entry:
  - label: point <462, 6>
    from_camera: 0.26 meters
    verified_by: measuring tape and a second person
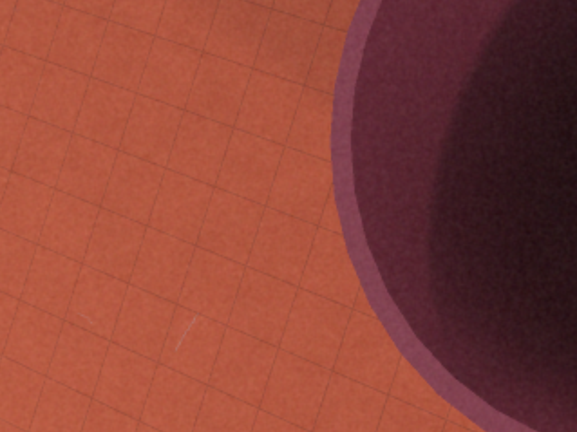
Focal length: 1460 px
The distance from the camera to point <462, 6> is 0.26 meters.
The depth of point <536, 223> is 0.31 meters.
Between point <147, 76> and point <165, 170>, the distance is 0.03 meters.
